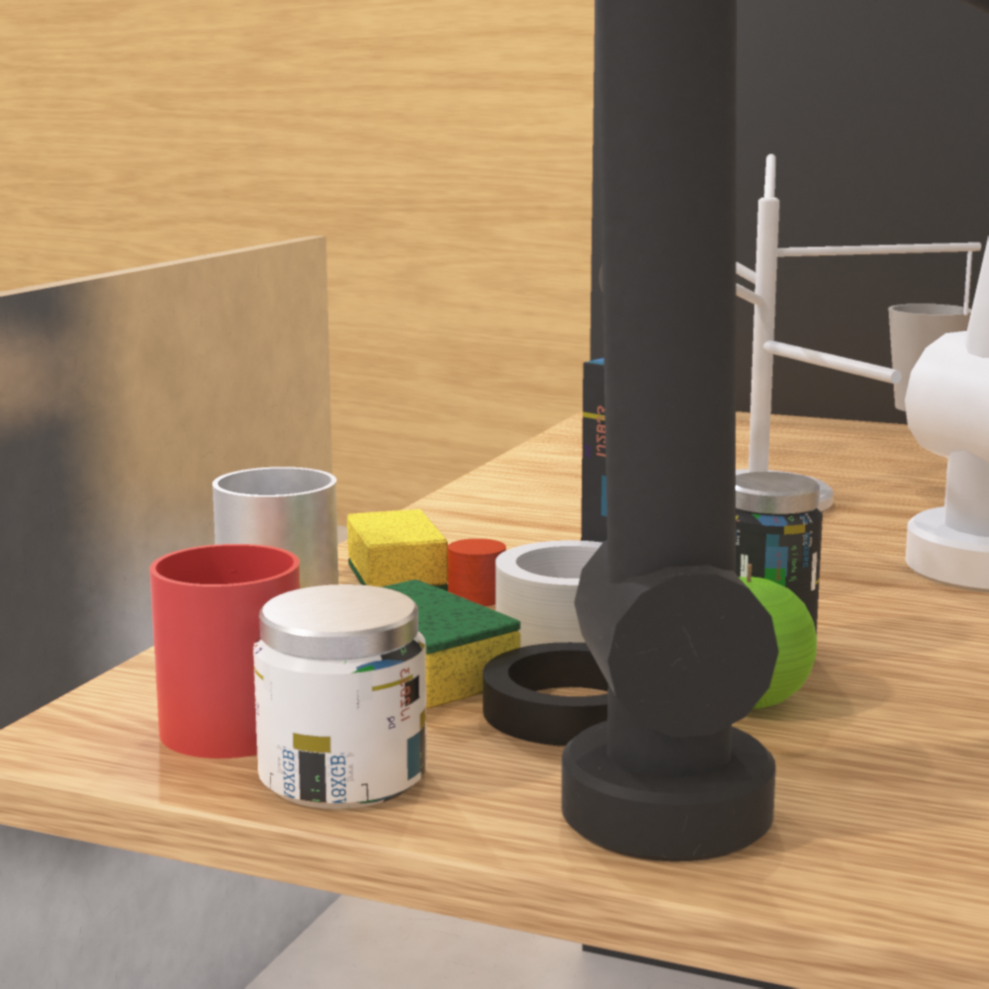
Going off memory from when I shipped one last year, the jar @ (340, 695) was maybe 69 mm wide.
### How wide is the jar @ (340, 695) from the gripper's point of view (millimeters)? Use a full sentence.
Measured across, the jar @ (340, 695) comes to 86 mm.

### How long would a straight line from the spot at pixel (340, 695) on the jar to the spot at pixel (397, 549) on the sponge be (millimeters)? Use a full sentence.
The vector from the spot at pixel (340, 695) on the jar to the spot at pixel (397, 549) on the sponge has a length of 355 mm.

